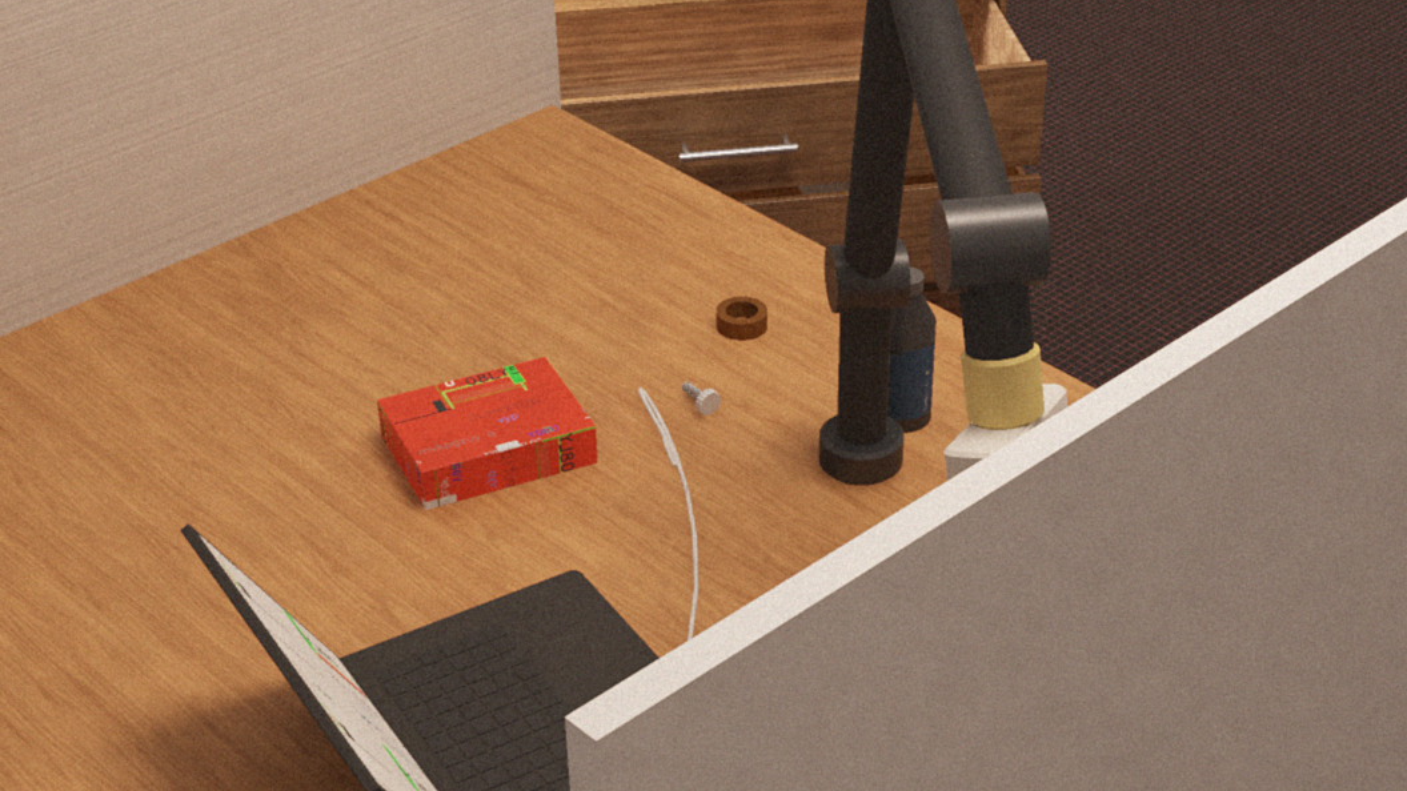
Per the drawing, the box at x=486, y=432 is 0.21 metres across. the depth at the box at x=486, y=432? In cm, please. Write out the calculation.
True size ≈ 21.0 cm, as given
Opposite edges: (394, 457), (580, 405)
Size in the image = √((580 − 394)² + (457 − 405)²) = 193 px
Focal length ≈ 2290 px
Distance from the camera = focal length × true size / size in the image = 2290 × 21.0 / 193 = 249.2 cm
